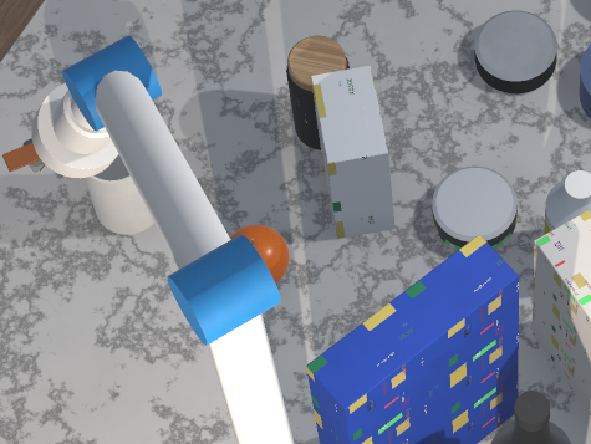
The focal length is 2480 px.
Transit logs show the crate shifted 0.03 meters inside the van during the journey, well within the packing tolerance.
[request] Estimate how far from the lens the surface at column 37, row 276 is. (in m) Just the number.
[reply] 2.51
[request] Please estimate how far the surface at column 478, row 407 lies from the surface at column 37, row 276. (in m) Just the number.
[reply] 0.48
